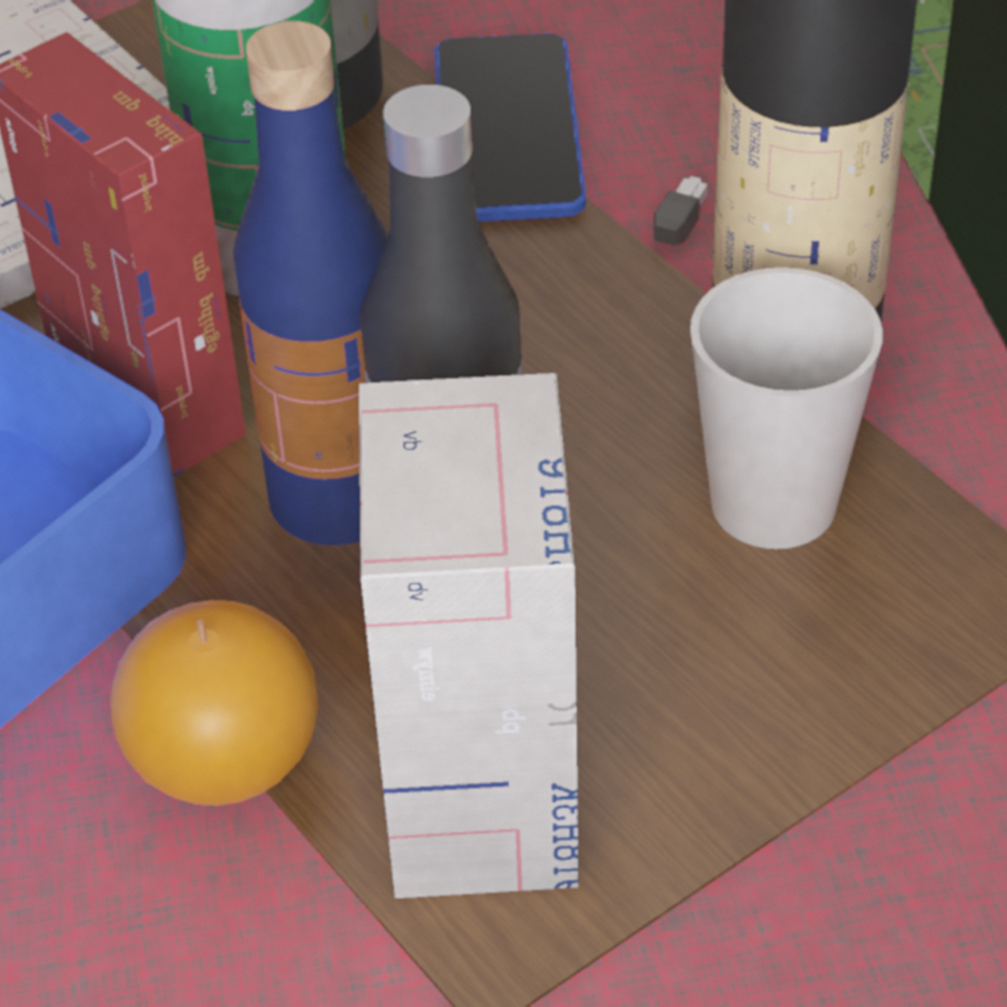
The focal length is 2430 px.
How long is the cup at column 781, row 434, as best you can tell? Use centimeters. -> about 11.3 centimetres
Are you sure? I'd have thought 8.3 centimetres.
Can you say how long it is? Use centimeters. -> about 11.3 centimetres
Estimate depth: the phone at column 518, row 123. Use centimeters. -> about 120.1 centimetres
